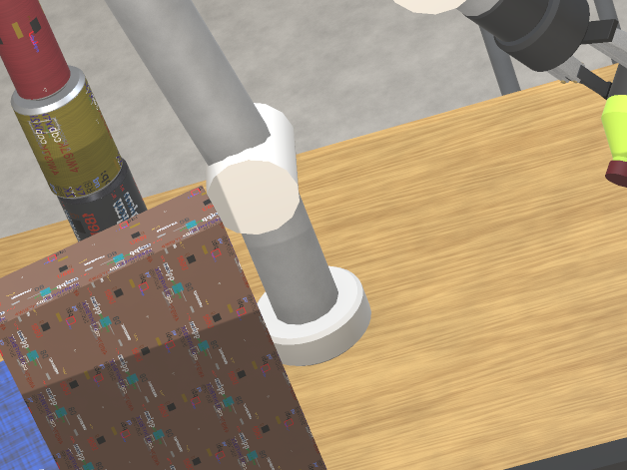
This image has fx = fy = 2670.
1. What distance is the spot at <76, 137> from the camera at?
2.48 m
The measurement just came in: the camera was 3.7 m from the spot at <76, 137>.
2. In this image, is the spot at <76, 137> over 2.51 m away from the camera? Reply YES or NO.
YES
